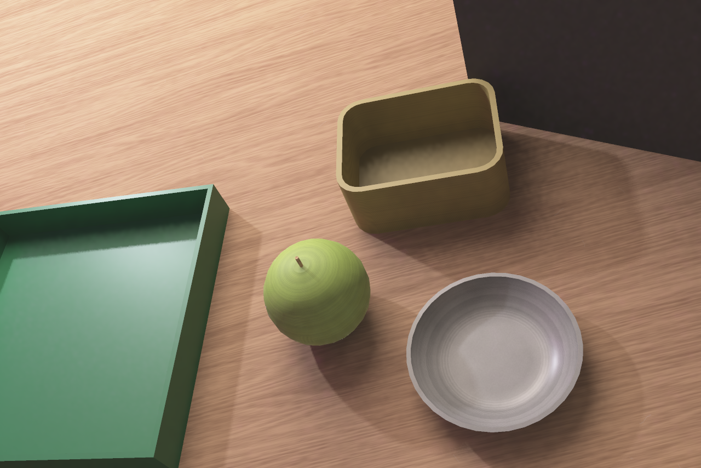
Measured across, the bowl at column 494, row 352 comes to 113 millimetres.
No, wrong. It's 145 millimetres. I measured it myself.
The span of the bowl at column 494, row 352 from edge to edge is 145 millimetres.
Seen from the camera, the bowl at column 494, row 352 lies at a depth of 631 millimetres.
